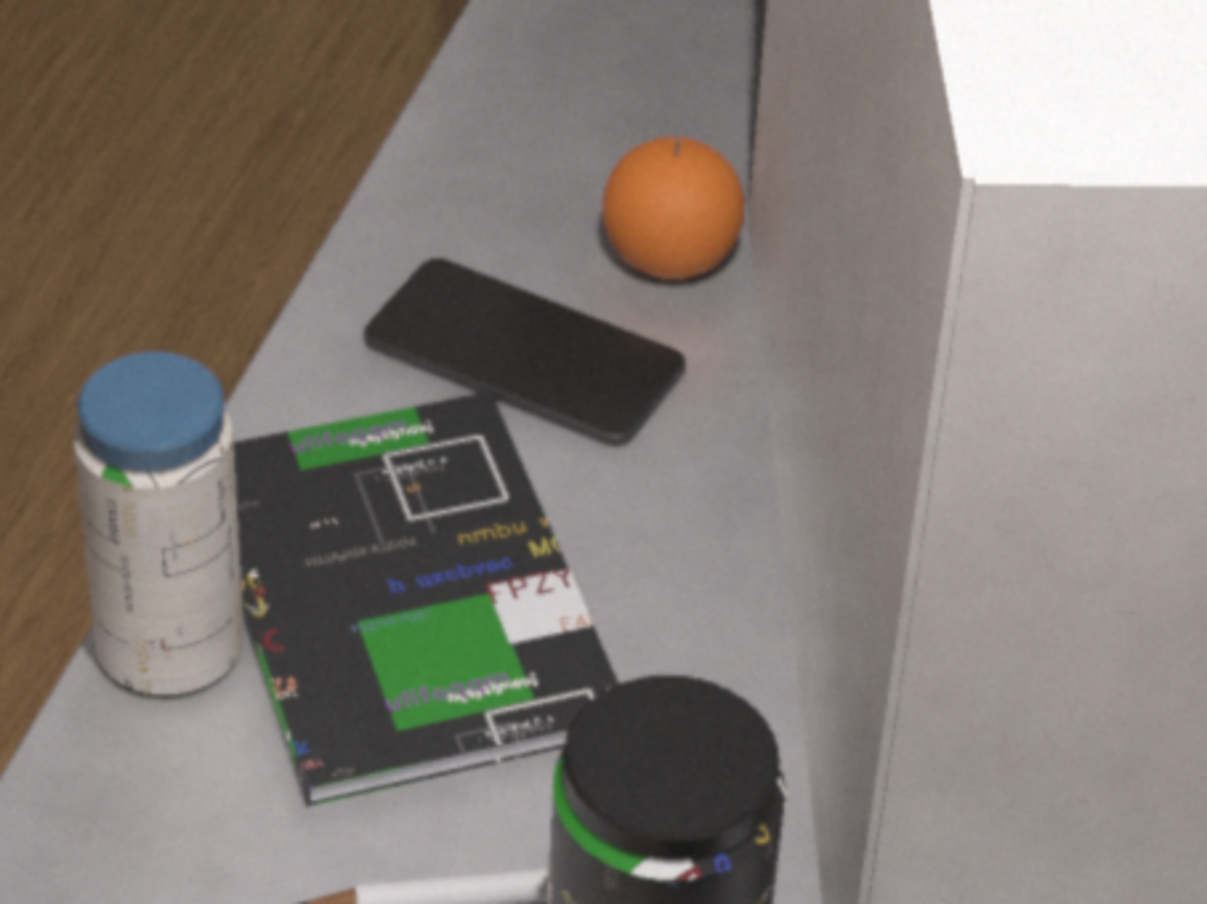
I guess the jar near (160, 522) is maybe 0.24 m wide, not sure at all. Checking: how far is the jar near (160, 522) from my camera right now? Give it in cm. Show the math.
True span ~ 6.4 cm
Opposite edges: (82, 527), (236, 518)
Span in pixels = sqrt((236 - 82)**2 + (527 - 518)**2) = 154 px
Focal length ~ 3260 px
Depth = focal length * true span / span in pixels = 3260 * 6.4 / 154 = 135.5 cm
